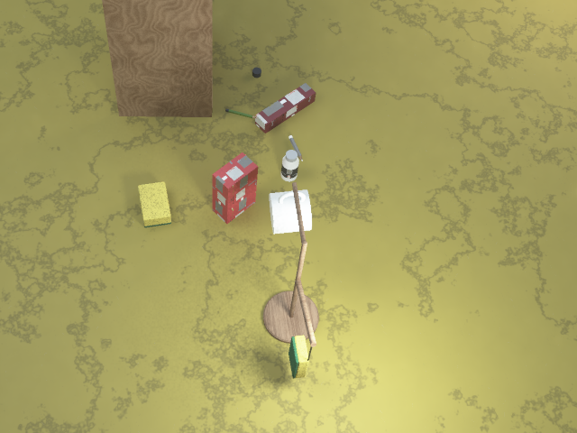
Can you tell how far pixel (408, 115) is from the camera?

2.44 m

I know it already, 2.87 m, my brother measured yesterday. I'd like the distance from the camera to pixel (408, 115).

2.87 m

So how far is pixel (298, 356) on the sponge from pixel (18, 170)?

1.08 m

